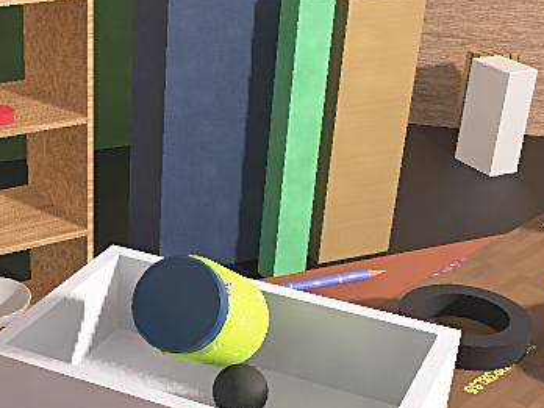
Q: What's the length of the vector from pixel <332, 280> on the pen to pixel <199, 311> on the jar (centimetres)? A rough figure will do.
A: 33 cm
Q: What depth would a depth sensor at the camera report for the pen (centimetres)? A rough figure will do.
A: 101 cm
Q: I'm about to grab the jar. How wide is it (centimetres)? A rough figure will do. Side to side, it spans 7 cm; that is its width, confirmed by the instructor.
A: 7 cm
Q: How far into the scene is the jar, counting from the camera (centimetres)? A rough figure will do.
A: 72 cm
